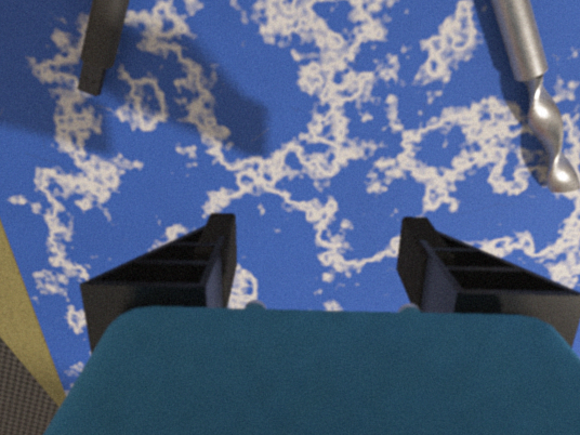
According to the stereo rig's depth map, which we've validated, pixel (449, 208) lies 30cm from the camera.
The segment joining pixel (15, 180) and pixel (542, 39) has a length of 32.3cm.
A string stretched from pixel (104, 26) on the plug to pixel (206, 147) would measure 8.5cm.
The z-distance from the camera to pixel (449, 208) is 30cm.
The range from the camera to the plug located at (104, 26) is 23.9cm.
